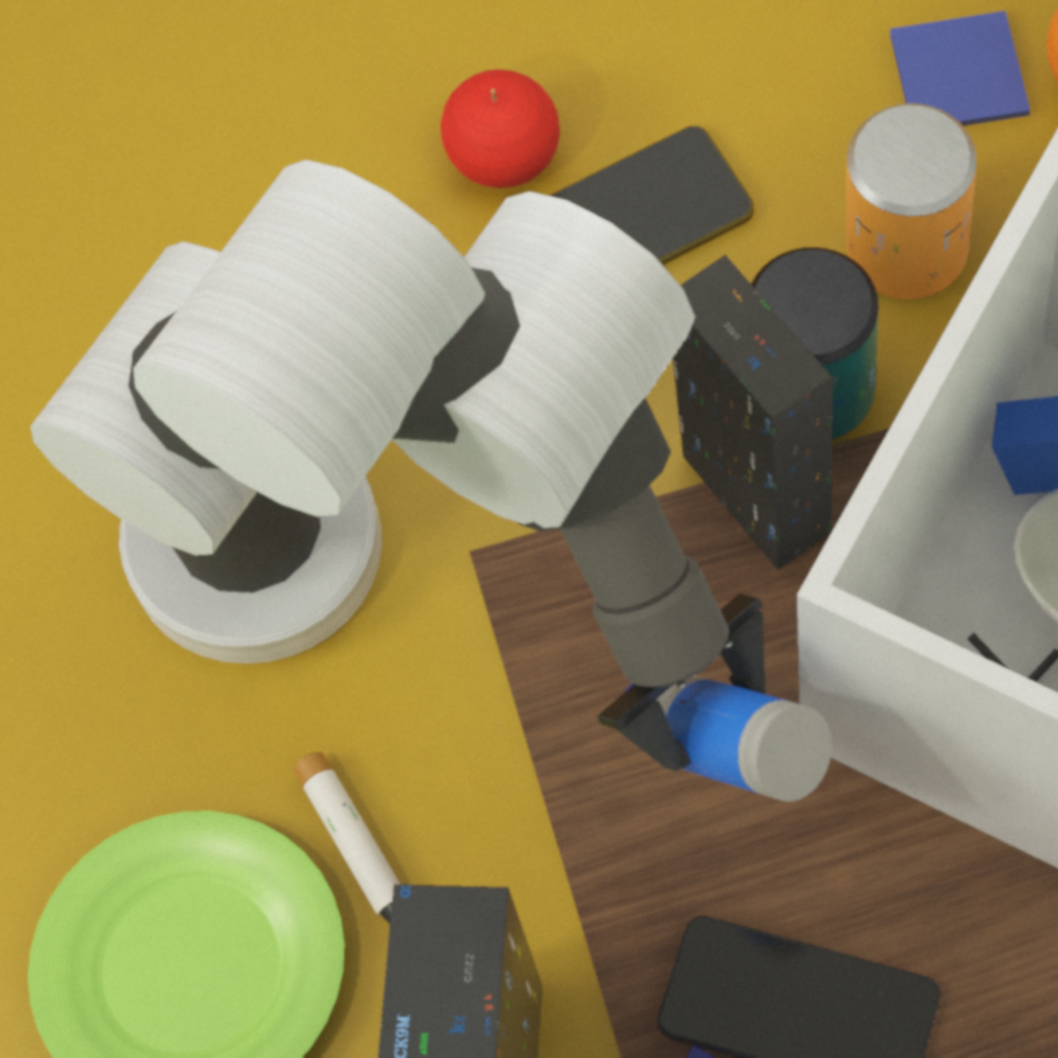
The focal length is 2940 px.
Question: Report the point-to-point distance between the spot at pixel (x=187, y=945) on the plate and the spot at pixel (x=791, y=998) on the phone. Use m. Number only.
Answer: 0.33

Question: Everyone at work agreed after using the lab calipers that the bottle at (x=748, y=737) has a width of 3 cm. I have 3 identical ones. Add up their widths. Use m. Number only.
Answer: 0.09

